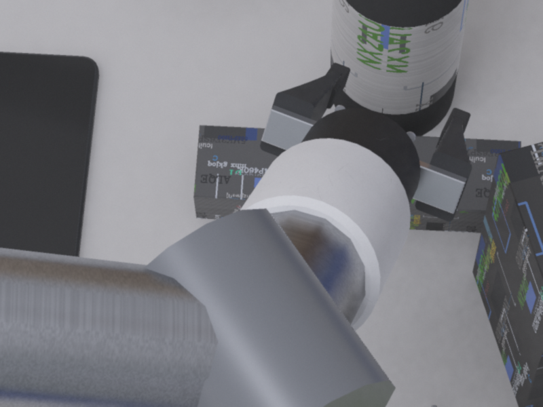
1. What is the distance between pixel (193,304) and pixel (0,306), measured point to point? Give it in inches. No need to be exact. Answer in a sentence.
It's about 3 inches.
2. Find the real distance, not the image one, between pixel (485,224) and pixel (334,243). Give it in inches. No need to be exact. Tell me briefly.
Straight line: 13 inches.
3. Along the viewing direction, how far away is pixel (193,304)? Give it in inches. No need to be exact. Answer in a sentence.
That's 29 inches.
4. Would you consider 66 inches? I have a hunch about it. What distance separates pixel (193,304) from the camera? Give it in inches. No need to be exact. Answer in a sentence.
It's roughly 29 inches from the lens.
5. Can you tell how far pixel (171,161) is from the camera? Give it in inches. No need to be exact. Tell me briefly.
Maybe 48 inches.
